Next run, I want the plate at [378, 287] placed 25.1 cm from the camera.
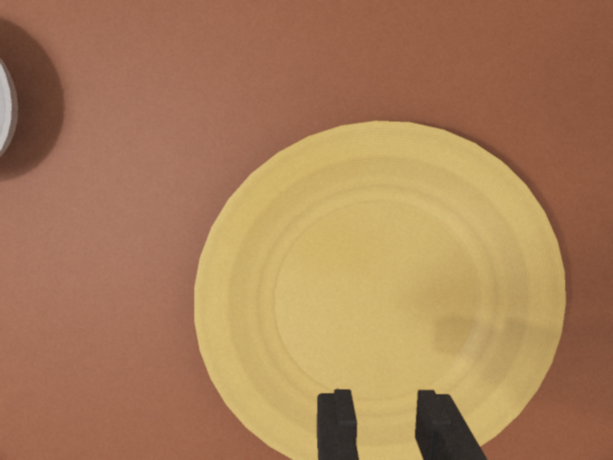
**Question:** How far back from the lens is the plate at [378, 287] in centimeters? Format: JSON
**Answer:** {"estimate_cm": 28.6}

